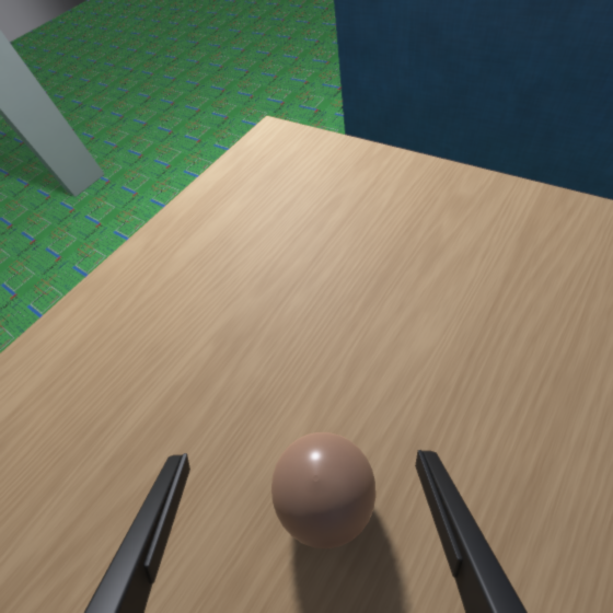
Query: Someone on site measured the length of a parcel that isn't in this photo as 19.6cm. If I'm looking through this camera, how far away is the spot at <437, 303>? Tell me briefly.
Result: About 28.6cm.
